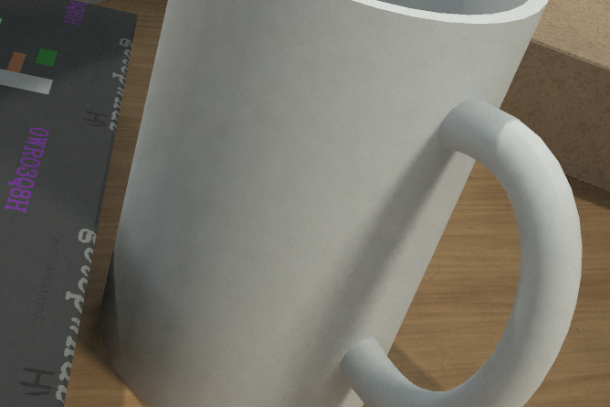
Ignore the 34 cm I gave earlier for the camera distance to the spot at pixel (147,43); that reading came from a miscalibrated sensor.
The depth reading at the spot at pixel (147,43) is 35 cm.
